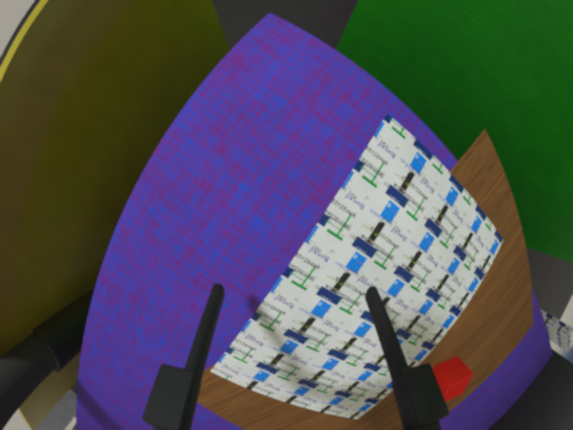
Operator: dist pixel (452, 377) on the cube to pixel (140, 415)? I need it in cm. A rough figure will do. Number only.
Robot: 44
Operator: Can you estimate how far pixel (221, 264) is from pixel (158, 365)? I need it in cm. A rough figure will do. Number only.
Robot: 16
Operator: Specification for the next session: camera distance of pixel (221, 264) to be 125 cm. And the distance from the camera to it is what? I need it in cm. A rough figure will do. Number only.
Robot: 18
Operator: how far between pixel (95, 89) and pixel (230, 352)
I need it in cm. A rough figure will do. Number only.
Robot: 28
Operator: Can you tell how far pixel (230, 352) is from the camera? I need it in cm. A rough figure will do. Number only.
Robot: 19
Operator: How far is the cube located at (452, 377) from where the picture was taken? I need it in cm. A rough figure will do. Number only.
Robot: 18
